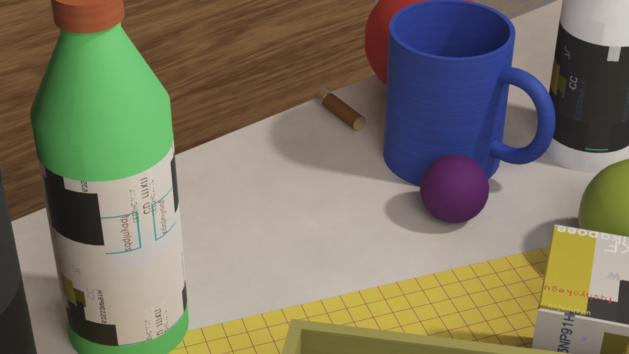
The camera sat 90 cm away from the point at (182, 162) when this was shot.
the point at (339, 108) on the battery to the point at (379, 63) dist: 5 cm
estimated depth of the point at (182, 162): 90 cm
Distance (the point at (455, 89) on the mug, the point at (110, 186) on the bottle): 29 cm
